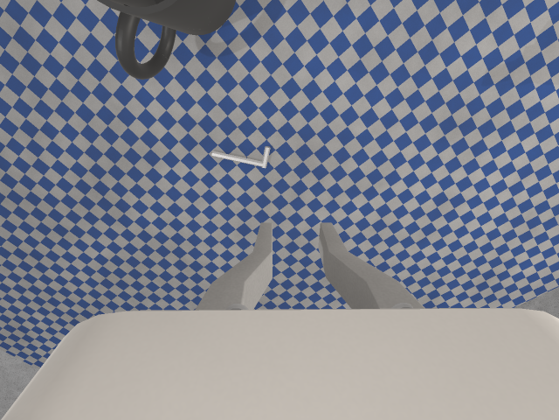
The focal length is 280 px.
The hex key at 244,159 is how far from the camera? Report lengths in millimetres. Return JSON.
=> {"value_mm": 284}
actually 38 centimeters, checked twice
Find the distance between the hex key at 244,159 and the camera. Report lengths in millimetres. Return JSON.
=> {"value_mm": 380}
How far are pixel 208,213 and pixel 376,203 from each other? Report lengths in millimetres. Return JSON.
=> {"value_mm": 248}
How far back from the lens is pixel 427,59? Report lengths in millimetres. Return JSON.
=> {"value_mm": 330}
